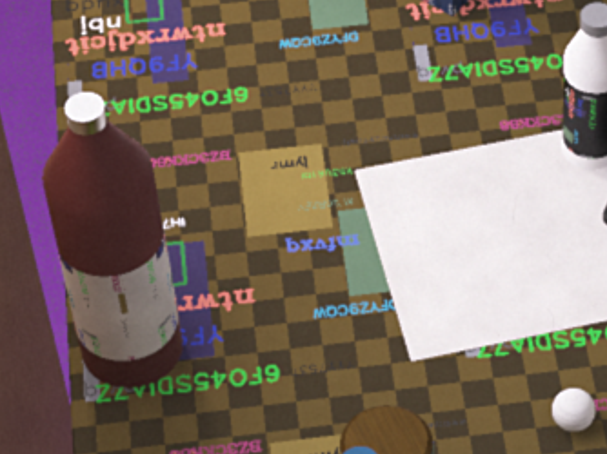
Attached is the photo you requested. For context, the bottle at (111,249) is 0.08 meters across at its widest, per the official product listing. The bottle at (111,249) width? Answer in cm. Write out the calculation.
True size = 8.0 cm (as stated)
So the width is 8.0 cm.
